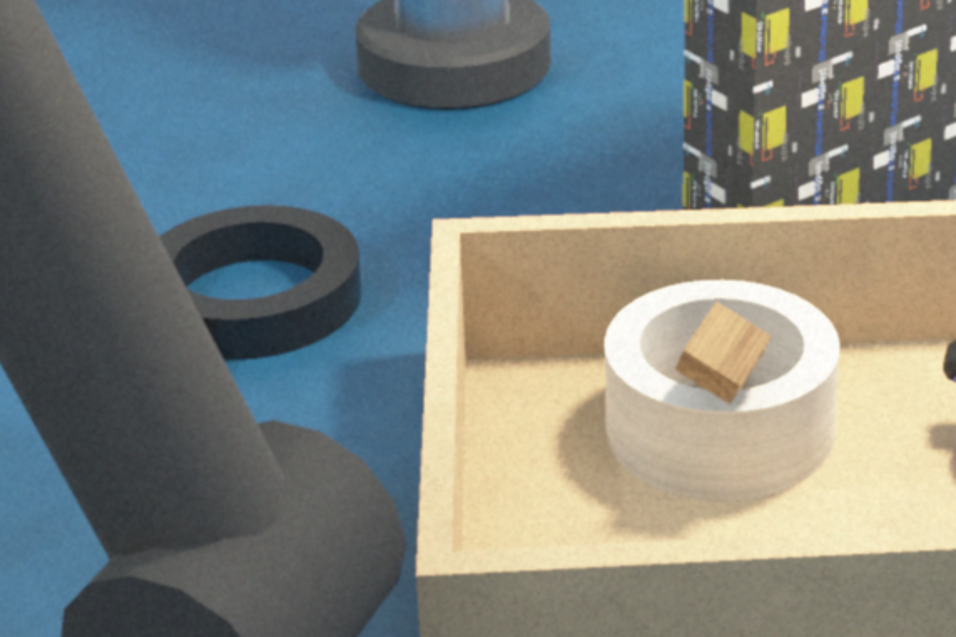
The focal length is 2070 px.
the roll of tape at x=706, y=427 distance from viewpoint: 90.4 cm
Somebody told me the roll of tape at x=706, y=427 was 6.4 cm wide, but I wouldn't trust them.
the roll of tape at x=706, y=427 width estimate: 10.3 cm
